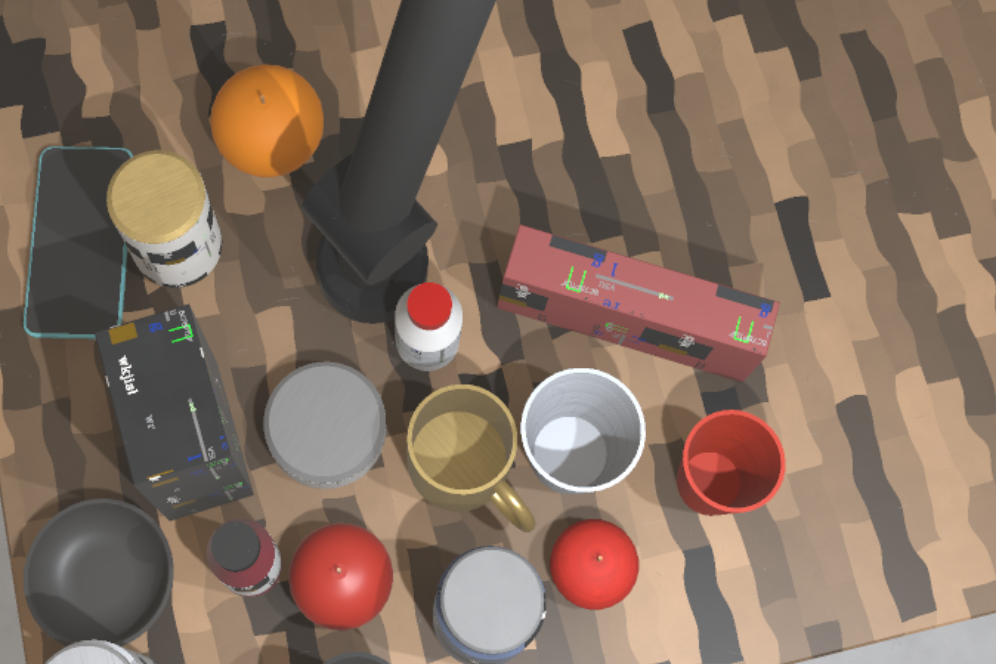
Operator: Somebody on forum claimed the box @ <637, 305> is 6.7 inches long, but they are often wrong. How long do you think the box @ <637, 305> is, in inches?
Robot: 7.3
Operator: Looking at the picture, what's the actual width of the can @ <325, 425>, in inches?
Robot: 3.3
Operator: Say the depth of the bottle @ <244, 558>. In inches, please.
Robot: 41.8
